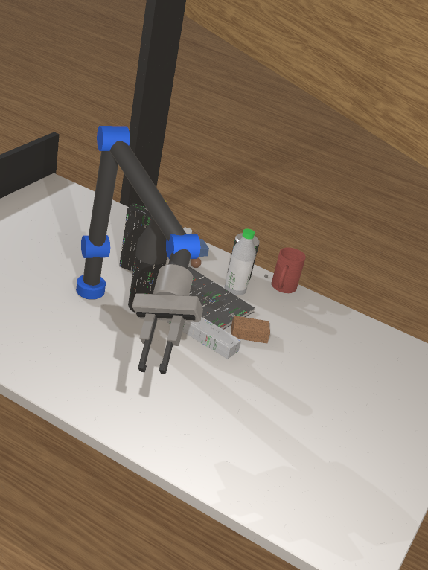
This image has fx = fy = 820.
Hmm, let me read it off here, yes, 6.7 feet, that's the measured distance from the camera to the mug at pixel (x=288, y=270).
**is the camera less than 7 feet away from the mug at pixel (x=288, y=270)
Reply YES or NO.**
YES

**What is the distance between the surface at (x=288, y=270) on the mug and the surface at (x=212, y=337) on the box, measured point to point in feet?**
~1.1 feet

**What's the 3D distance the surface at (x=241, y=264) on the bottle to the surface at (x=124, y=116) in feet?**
~9.2 feet

